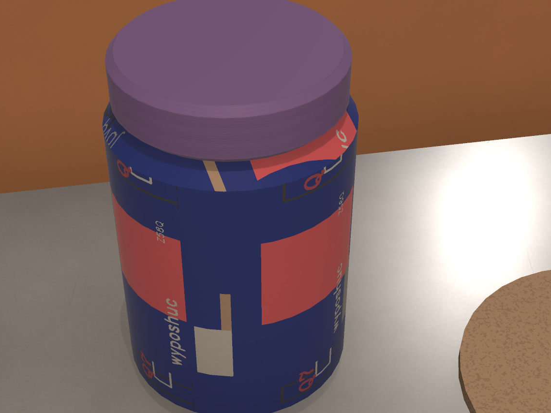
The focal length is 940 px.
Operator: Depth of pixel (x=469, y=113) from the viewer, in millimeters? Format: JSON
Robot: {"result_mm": 371}
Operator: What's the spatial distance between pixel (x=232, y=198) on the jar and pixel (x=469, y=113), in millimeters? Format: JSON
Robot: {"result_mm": 181}
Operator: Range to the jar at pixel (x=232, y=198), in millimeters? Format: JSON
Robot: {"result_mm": 215}
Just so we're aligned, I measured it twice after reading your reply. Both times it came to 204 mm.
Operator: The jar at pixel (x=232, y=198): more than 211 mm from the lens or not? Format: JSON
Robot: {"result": false}
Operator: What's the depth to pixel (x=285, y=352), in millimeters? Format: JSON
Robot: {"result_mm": 238}
